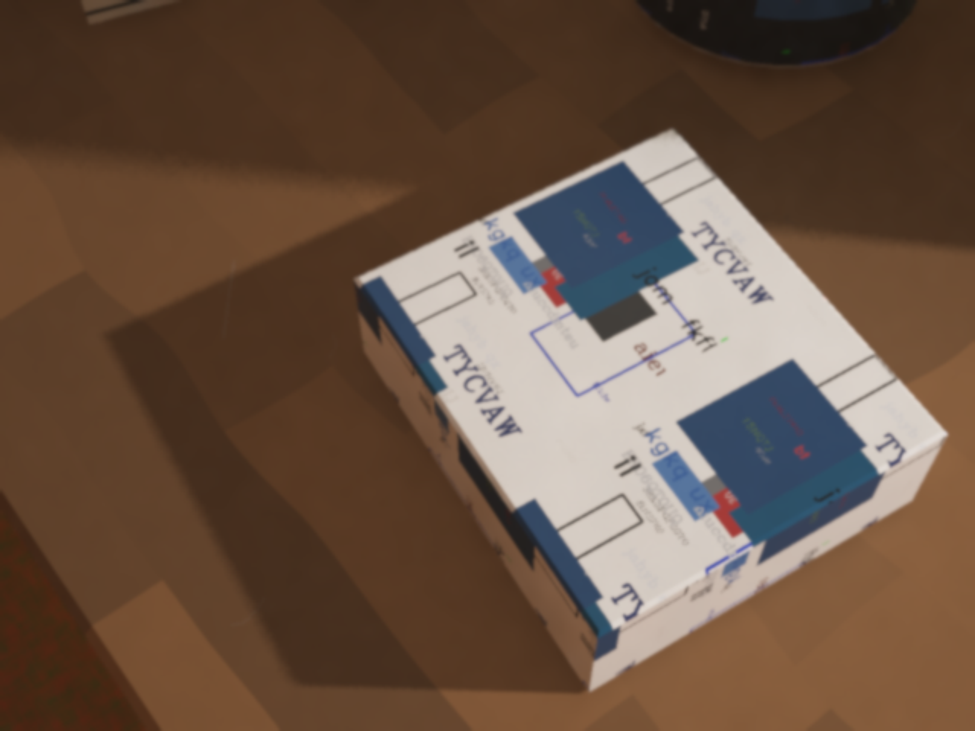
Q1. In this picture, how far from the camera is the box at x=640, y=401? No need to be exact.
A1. Depth: 10 inches.

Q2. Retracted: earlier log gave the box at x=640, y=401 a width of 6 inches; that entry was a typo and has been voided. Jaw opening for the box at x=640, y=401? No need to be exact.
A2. Around 3 inches, I'd say.

